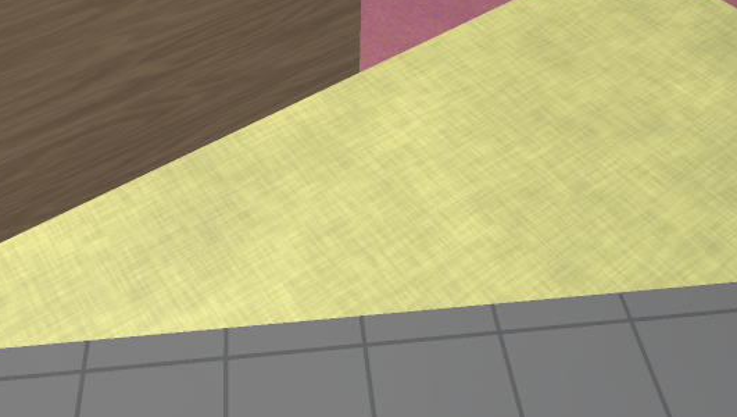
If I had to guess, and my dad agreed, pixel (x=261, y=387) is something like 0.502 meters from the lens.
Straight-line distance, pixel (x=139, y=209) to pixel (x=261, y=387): 0.093 meters.
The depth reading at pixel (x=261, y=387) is 0.213 meters.
